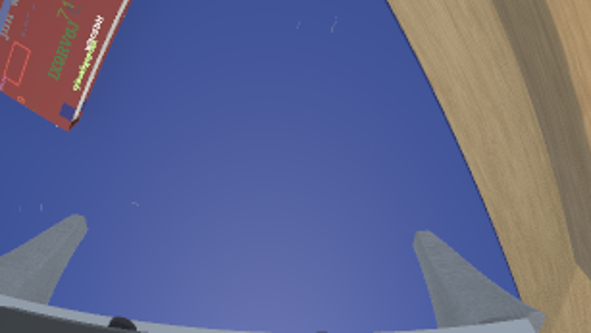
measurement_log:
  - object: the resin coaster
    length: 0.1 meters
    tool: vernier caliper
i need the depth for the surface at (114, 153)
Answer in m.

Depth: 0.269 meters.

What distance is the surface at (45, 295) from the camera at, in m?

Around 0.092 meters.

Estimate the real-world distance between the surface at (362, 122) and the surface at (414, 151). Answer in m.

The distance is about 0.041 meters.

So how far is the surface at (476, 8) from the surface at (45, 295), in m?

Somewhere around 0.948 meters.

